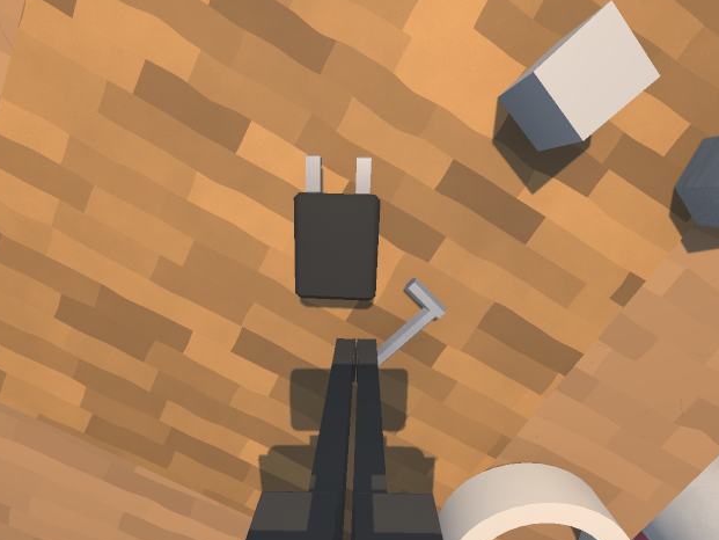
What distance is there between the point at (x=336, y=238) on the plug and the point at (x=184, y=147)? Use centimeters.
8.4
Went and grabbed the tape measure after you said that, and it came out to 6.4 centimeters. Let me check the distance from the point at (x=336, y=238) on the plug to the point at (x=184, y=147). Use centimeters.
6.4
